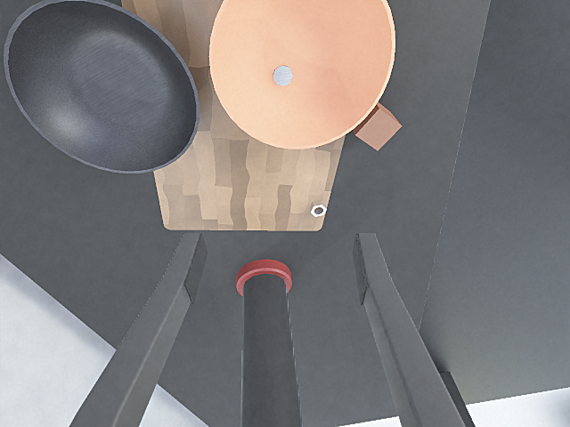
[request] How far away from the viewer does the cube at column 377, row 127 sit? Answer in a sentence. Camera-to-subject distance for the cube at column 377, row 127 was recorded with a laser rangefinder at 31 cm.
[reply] The distance between the lens and the cube at column 377, row 127 is 31 cm.
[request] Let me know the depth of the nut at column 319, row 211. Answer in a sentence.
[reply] The distance between the lens and the nut at column 319, row 211 is 41.4 cm.
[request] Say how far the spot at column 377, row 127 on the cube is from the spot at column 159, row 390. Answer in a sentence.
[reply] The spot at column 377, row 127 on the cube and the spot at column 159, row 390 are 87.7 cm apart.
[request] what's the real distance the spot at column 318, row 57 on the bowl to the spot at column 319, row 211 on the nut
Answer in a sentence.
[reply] Going straight from the spot at column 318, row 57 on the bowl to the spot at column 319, row 211 on the nut covers 18.7 cm.
